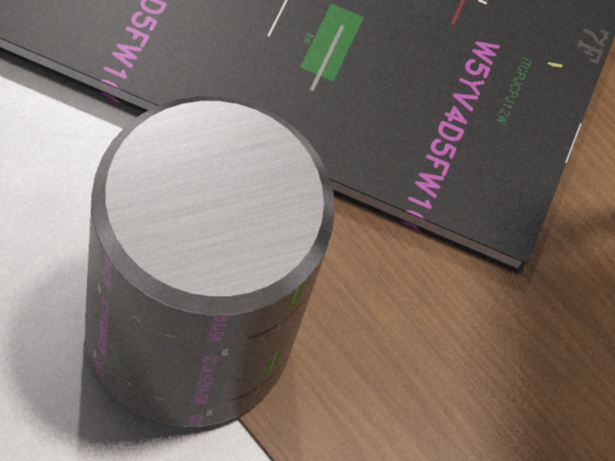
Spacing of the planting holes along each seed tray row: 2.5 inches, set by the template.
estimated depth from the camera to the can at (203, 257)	20 inches
